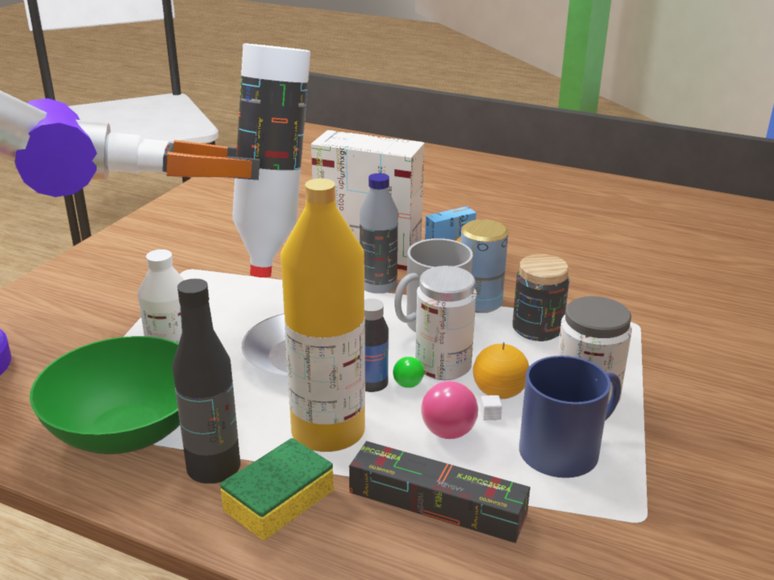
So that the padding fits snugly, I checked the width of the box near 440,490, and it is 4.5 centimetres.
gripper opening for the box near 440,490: 4.5 centimetres.
